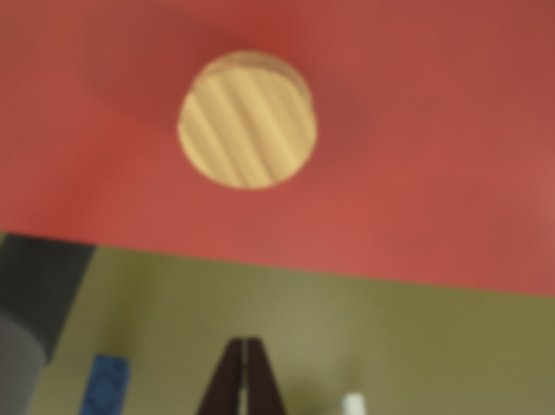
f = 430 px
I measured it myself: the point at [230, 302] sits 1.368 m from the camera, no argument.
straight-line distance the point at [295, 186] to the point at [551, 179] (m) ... 0.165
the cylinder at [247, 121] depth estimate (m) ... 0.19
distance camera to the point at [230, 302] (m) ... 1.368
